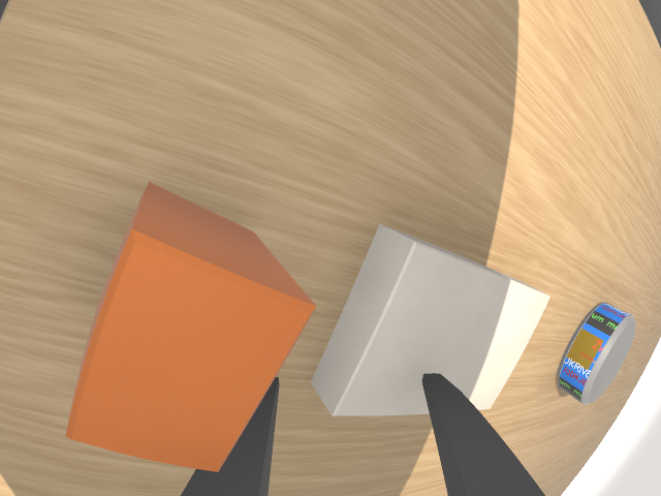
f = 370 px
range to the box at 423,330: 12.7cm
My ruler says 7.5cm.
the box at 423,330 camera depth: 7.5cm
